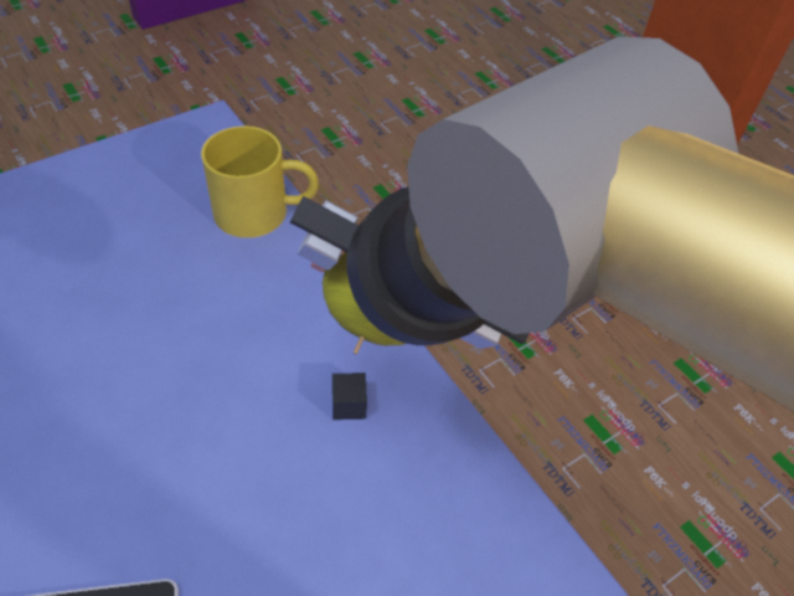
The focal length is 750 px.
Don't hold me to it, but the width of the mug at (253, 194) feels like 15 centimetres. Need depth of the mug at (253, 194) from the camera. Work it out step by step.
Real size ~ 11.3 cm
Endpoints: (212, 135), (283, 219)
Apparent size = sqrt((283 - 212)**2 + (219 - 135)**2) = 110 px
Distance = focal length * real size / apparent size = 750 * 11.3 / 110 = 77.0 cm
